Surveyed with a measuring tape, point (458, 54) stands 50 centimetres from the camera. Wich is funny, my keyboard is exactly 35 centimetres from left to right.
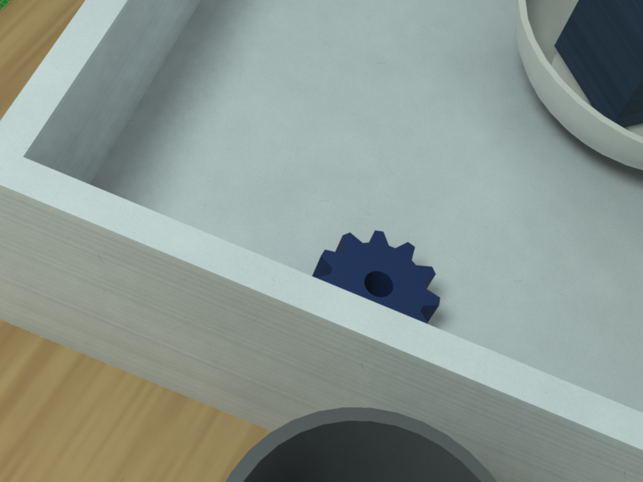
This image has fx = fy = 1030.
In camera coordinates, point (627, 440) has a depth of 30.7 centimetres.
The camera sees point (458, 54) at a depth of 50 centimetres.
